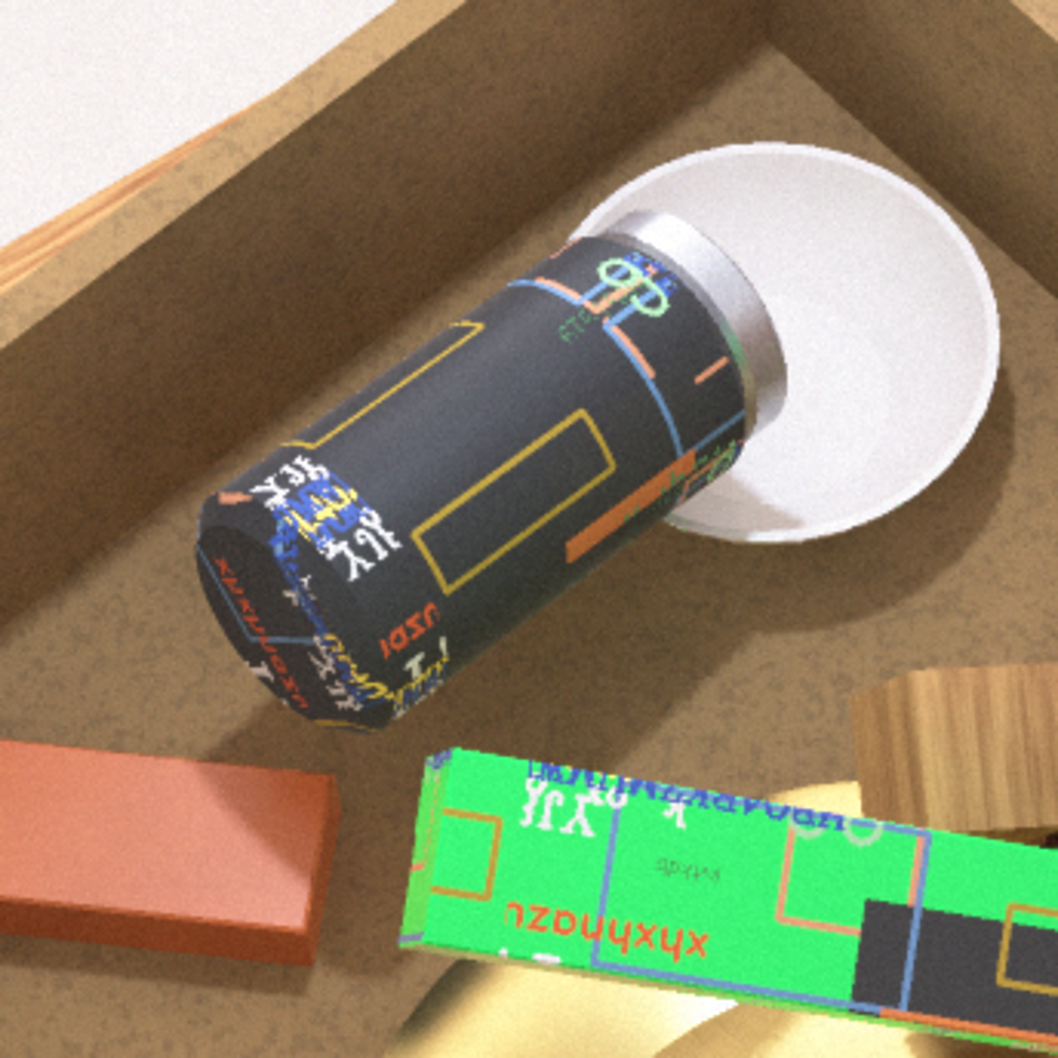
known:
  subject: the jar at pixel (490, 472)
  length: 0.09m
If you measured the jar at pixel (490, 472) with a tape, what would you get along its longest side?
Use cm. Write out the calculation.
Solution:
True size = 9.0 cm (your figure)
No estimate is needed, so the answer is 9.0 cm.
